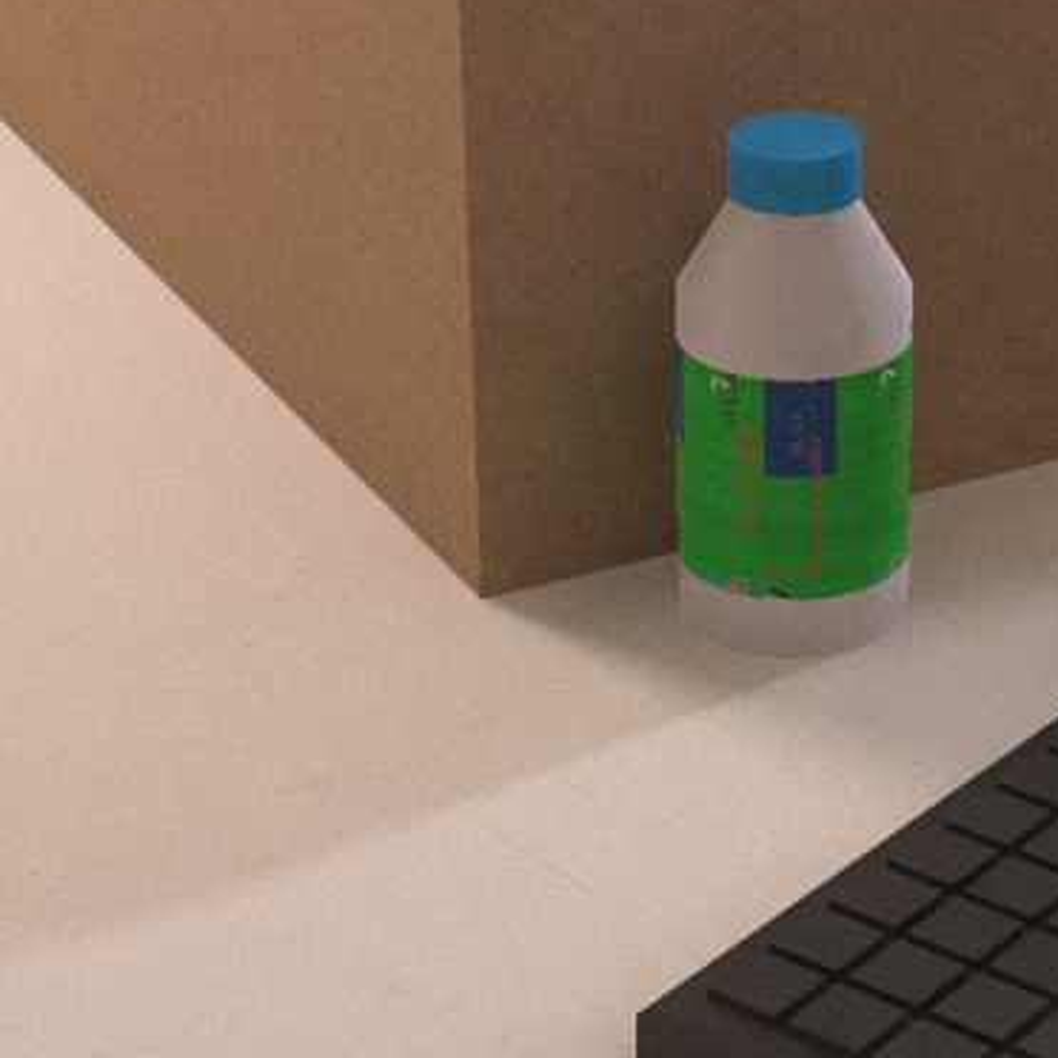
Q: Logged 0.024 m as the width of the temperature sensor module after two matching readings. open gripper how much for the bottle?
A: 0.053 m
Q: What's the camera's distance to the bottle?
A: 0.831 m
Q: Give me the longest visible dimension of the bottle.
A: 0.123 m
